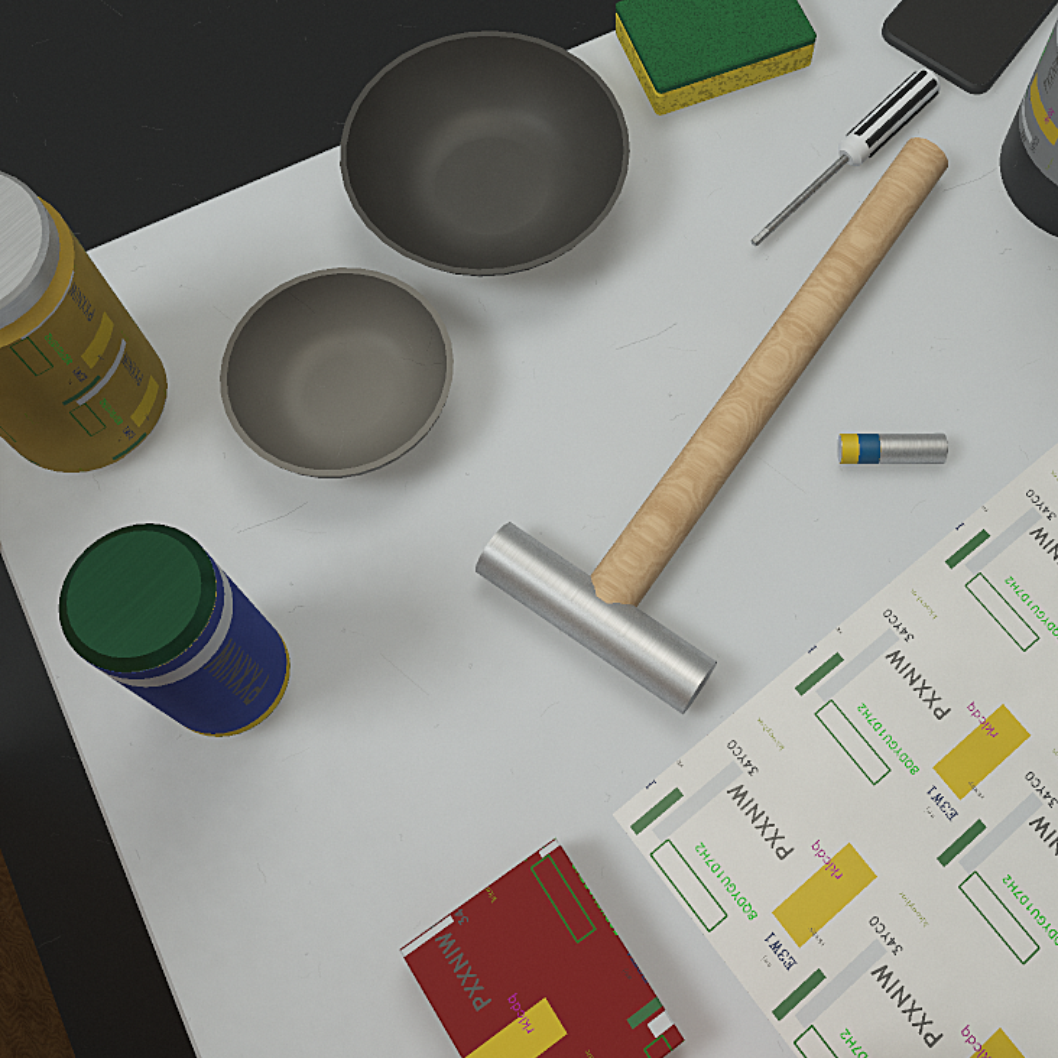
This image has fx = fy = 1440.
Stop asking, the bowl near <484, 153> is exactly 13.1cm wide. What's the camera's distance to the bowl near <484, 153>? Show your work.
Real size ≈ 13.1 cm (as stated)
Edges: (340, 153), (629, 153)
Apparent size = 629 - 340 = 289 px
Depth = focal length × real size / apparent size = 1440 × 13.1 / 289 = 65.3 cm
